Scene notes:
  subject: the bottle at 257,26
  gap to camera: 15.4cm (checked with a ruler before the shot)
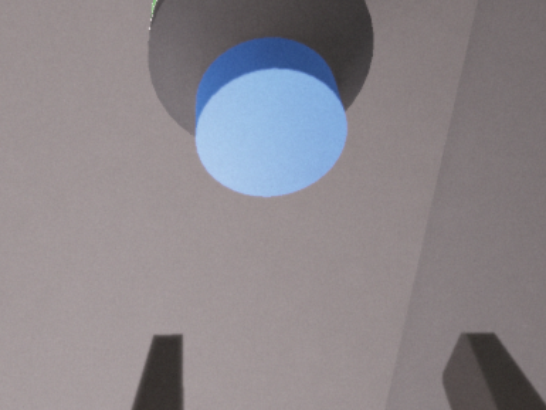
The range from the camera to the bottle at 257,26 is 15.4cm.
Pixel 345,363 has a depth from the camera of 39.7cm.
